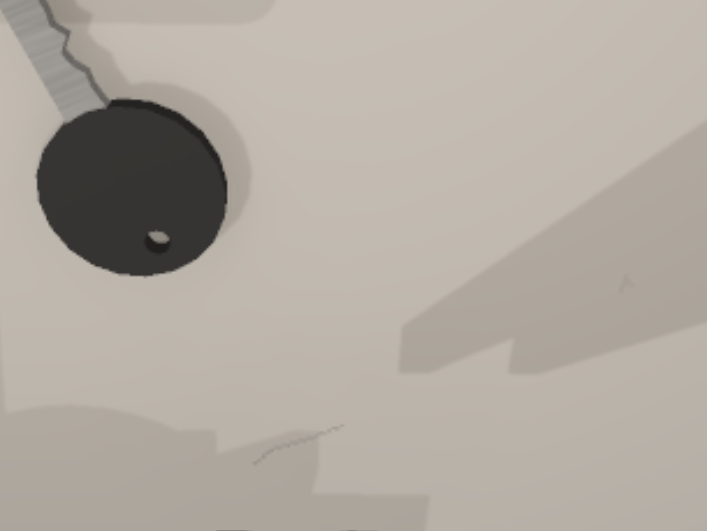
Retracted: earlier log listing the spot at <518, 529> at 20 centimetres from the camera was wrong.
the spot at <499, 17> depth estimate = 10.2 centimetres
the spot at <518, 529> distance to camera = 15.7 centimetres
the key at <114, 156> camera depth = 10.6 centimetres
